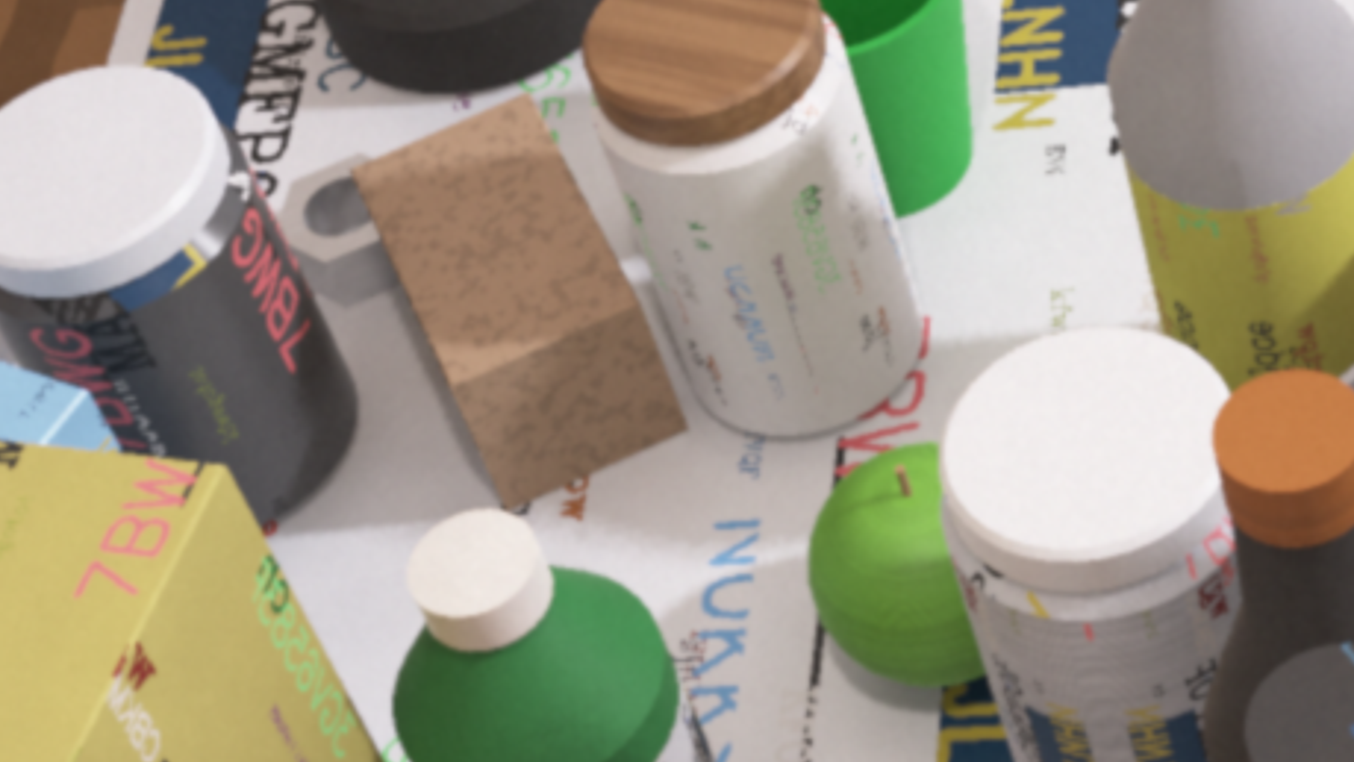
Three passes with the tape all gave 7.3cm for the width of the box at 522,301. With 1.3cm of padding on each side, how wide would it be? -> 9.9cm
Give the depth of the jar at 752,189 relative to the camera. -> 126.7cm
